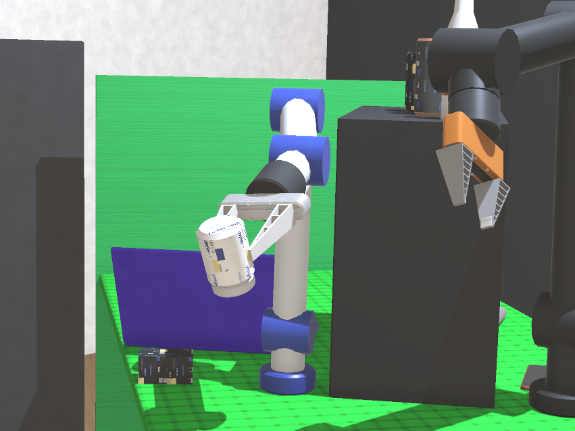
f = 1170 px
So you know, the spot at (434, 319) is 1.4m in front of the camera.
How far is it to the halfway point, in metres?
0.7m.
